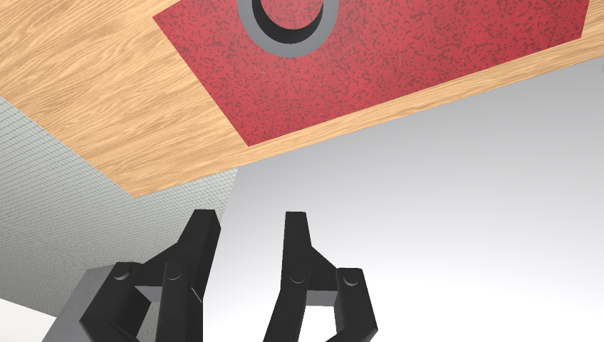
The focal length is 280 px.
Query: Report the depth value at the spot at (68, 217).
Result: Estimated at 1862mm.
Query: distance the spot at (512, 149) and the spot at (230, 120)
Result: I'd say 637mm.
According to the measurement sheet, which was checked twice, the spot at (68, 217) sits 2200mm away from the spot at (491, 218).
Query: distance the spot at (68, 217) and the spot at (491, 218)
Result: No need to estimate: it's 2200mm.
